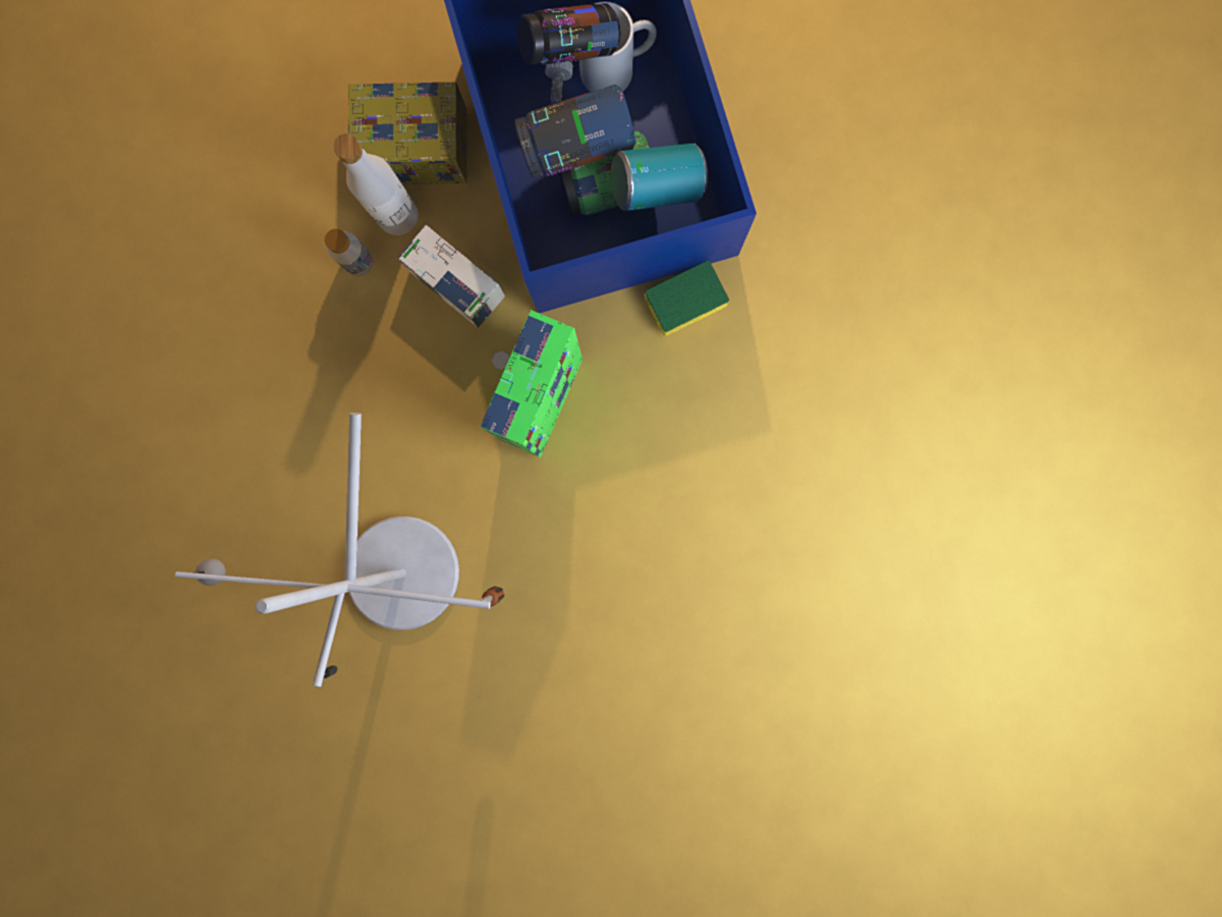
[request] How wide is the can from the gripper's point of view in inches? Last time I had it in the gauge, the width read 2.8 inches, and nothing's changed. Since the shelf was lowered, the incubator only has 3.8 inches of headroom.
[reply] 2.8 inches
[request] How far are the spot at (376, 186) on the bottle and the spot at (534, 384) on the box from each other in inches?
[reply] About 13.3 inches
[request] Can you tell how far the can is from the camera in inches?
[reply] About 42.7 inches
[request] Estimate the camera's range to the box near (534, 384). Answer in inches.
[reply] About 39.9 inches
